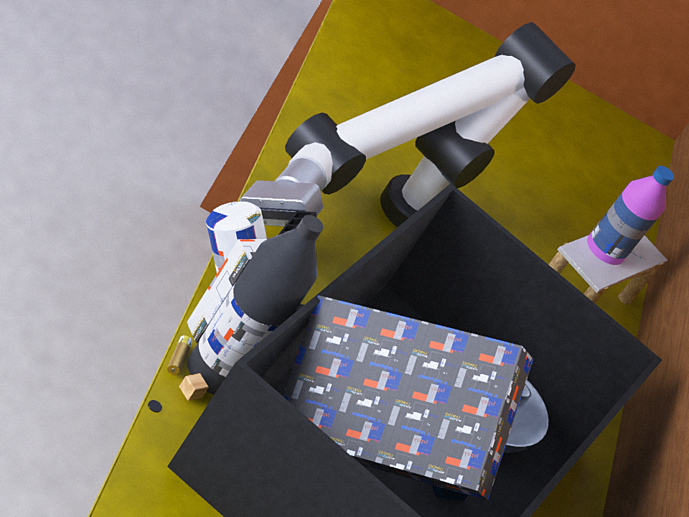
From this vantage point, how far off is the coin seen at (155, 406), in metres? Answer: 2.81 m
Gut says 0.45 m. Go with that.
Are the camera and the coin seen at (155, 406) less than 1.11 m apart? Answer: no
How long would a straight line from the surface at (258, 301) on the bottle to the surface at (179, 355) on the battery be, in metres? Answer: 0.18 m
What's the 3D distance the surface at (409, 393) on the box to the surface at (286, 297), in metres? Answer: 0.21 m
